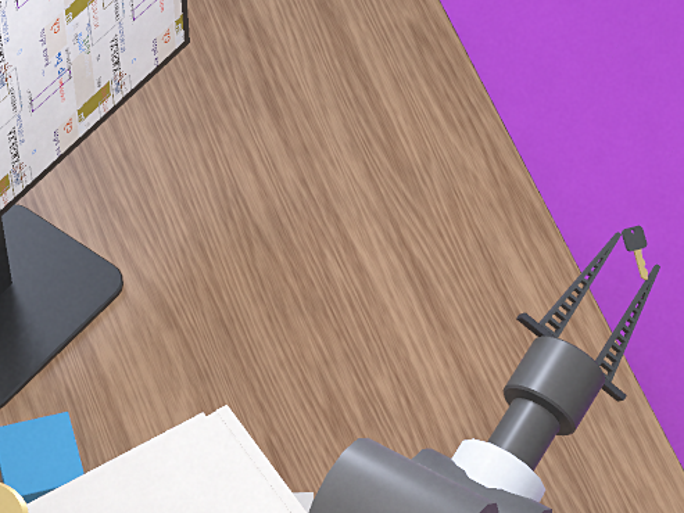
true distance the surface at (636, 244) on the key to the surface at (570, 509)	0.36 m
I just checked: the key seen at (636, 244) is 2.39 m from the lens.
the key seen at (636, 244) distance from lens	2.39 m
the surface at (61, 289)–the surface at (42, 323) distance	0.04 m
